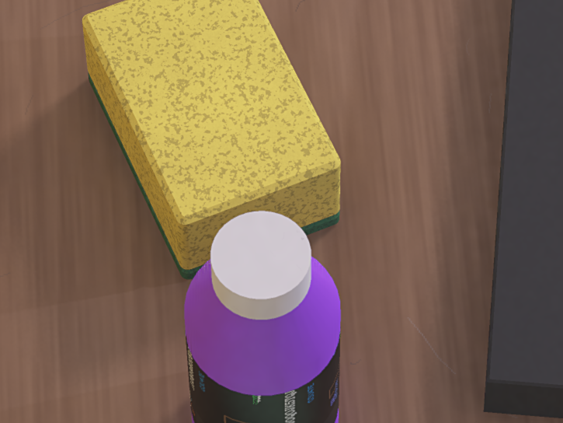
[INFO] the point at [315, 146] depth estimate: 1.02 meters
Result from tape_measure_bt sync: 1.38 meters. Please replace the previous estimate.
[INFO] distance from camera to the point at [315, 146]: 1.38 meters
